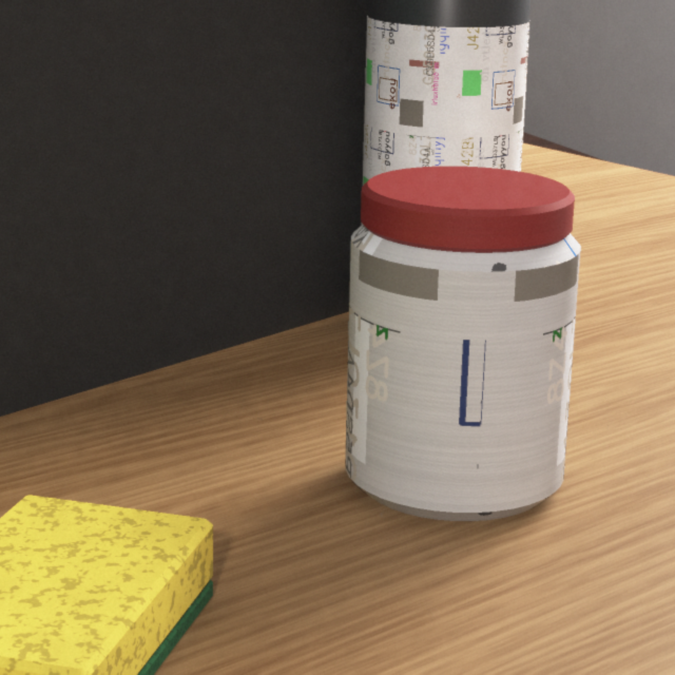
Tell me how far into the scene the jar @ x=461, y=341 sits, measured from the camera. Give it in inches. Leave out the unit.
20.7

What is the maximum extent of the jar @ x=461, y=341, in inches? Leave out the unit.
5.1

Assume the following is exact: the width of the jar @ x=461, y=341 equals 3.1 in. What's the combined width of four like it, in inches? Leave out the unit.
12.4

